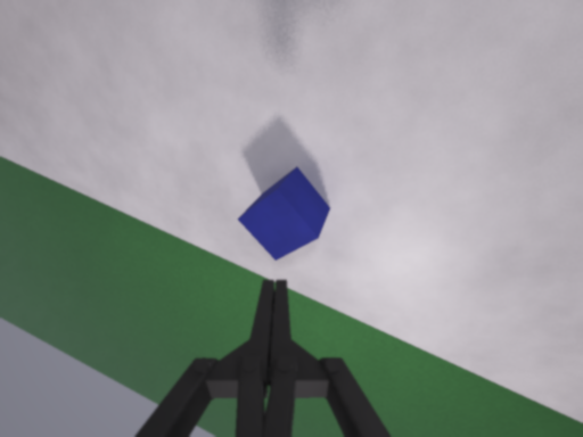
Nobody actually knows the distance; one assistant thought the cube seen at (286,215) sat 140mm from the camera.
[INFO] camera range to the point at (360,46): 147mm
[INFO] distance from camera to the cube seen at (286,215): 171mm
